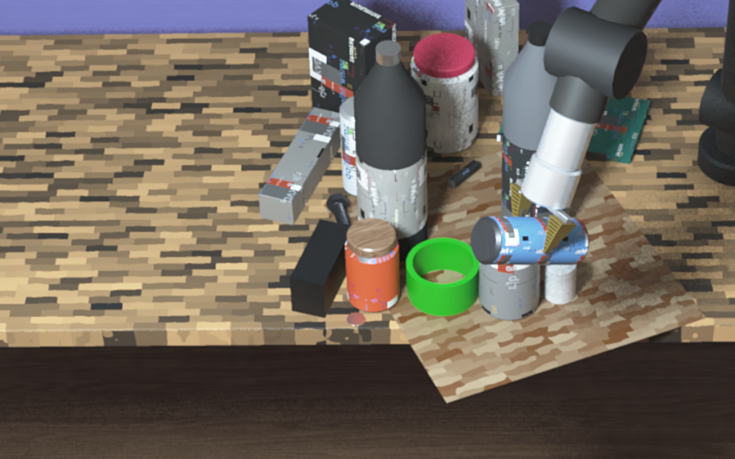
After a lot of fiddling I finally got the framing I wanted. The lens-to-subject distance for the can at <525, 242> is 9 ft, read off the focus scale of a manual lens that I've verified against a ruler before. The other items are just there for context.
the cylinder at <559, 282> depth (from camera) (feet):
10
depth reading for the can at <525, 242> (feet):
9
